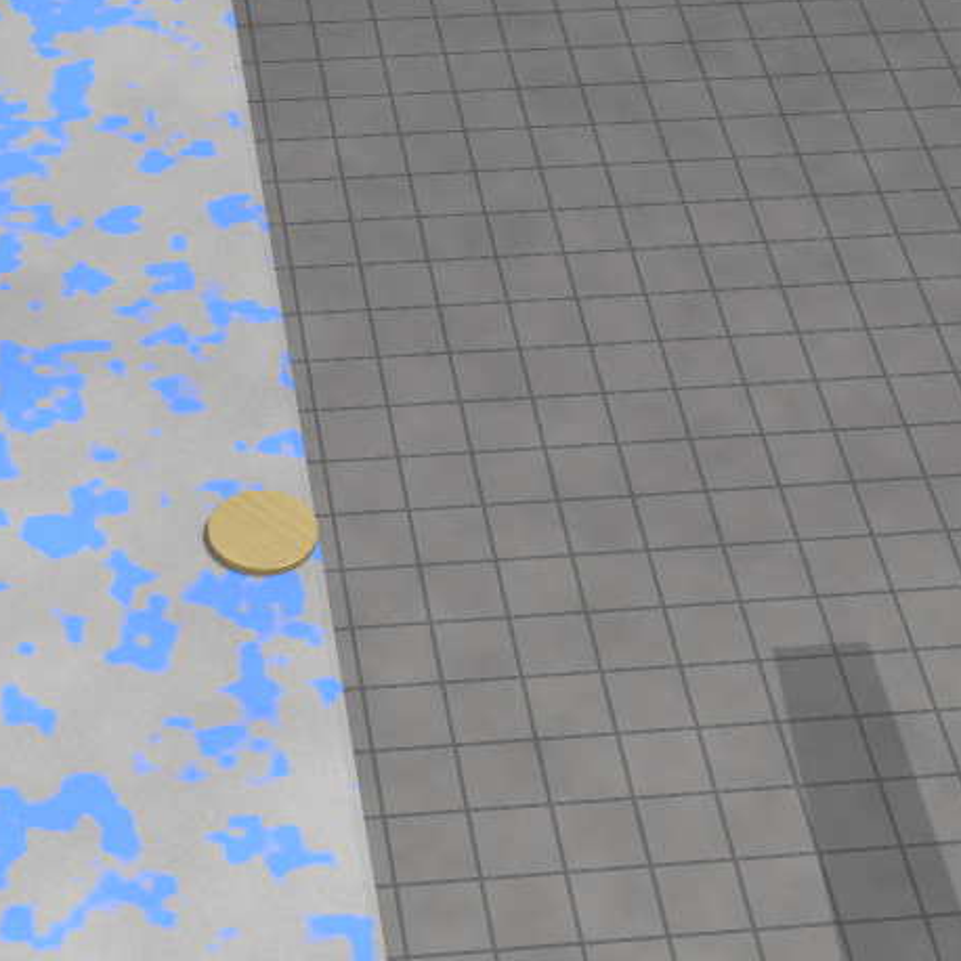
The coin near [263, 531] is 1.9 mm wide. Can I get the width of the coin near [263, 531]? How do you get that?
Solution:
1.9 mm can't be right, so I'll go by the picture.
Depth ~ 46.0 cm
Edge pixels: (208, 531), (317, 531)
Size in pixels = 317 - 208 = 109 px
Focal length ~ 2690 px
True size = depth * size in pixels / focal length = 46.0 * 109 / 2690 = 1.9 cm
